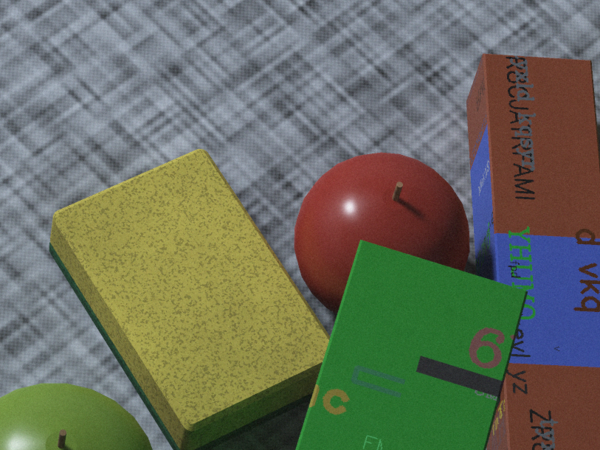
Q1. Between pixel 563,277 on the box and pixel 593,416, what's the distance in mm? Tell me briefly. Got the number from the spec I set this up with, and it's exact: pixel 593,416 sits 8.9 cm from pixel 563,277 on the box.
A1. It comes to 89 mm.

